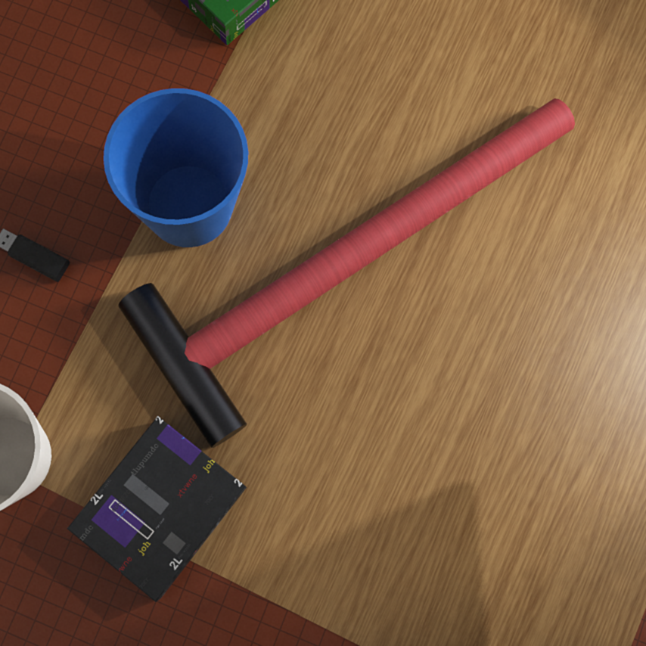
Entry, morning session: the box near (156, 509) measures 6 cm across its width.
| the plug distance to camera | 53 cm |
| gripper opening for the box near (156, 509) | 6 cm |
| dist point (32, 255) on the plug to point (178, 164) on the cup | 10 cm |
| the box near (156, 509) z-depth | 48 cm |
